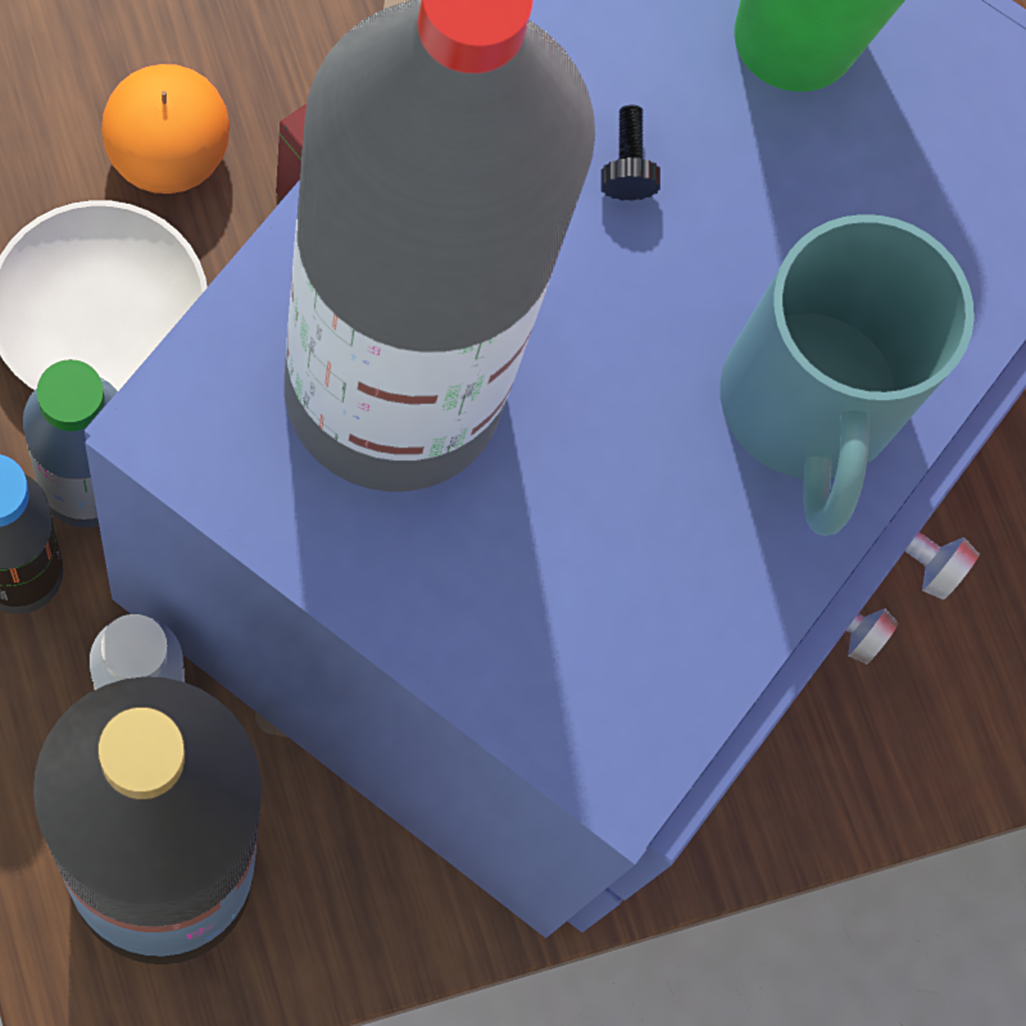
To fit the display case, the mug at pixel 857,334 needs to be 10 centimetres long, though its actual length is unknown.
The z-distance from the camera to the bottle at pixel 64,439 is 106 centimetres.
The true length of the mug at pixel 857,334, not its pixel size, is 11 centimetres.
